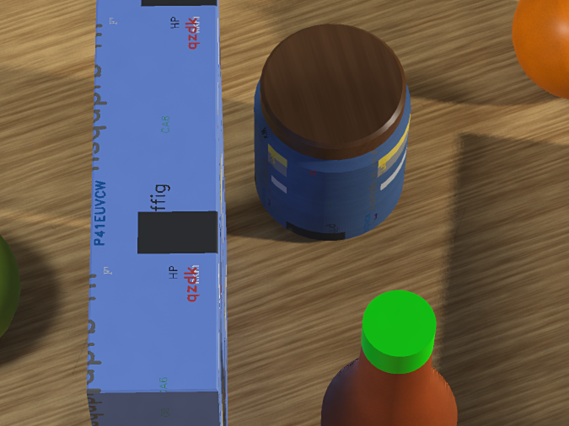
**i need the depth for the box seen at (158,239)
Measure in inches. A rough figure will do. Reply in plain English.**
Somewhere near 38 inches.

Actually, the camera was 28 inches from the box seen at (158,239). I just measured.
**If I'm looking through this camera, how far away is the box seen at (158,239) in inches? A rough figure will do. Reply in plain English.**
I'll go with the given 28 inches.

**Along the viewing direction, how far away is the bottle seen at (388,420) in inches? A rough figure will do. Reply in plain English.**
30 inches from the camera.

